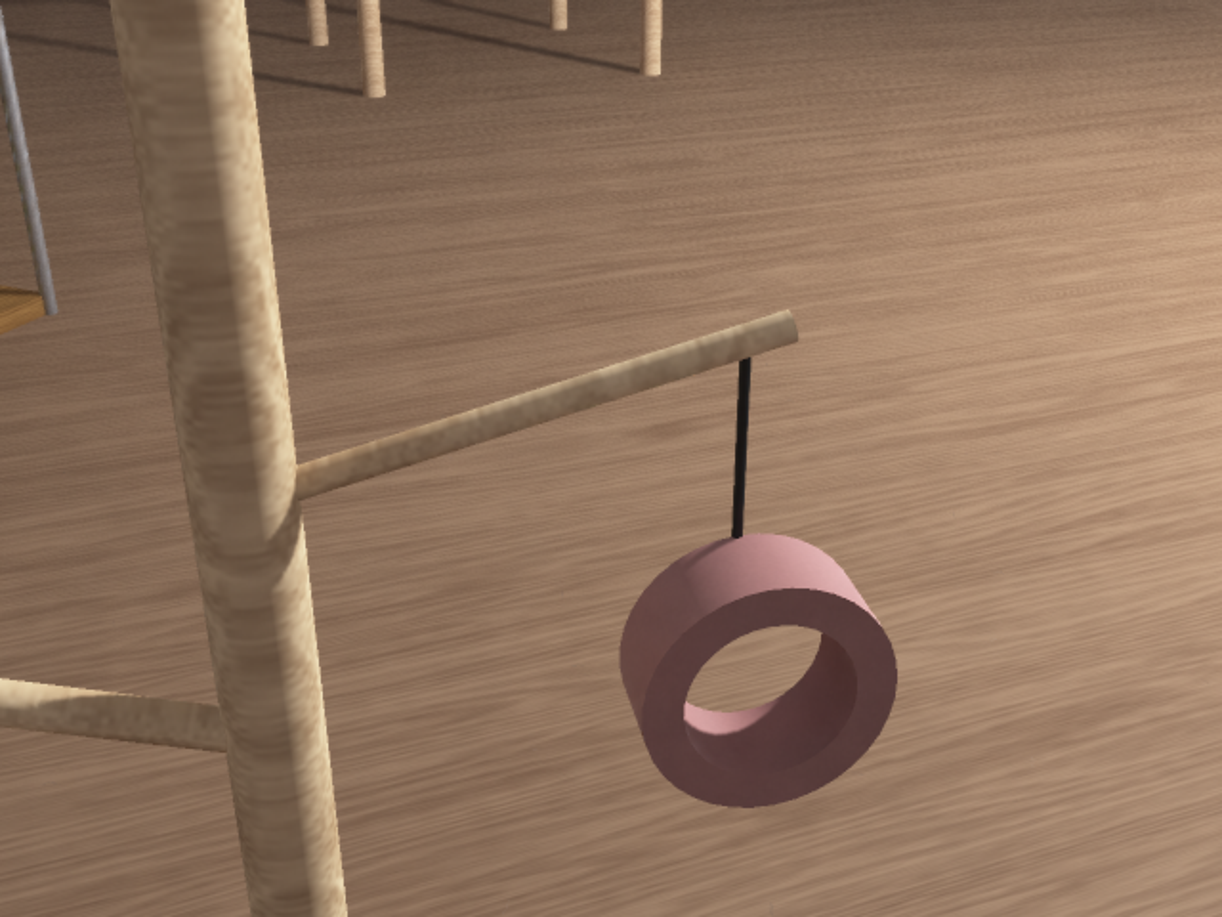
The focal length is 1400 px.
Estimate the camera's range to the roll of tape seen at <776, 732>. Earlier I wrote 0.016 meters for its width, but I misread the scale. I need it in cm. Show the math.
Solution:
Actual size ~ 4.5 cm
Opposite edges: (639, 719), (875, 618)
Size in pixels = sqrt((875 - 639)**2 + (719 - 618)**2) = 257 px
Depth = focal length * actual size / size in pixels = 1400 * 4.5 / 257 = 24.5 cm
